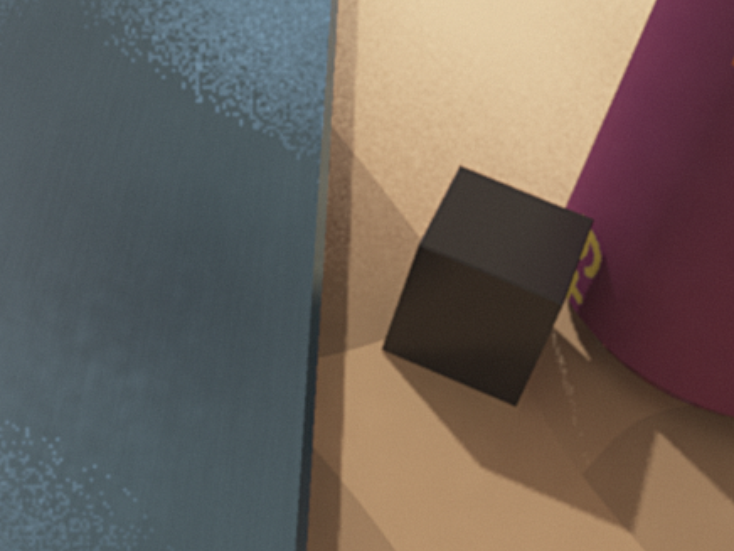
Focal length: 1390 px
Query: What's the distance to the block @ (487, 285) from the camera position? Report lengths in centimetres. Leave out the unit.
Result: 22
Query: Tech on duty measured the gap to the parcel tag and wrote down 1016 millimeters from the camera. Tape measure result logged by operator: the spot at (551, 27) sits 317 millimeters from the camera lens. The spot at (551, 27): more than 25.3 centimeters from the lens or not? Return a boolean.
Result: true
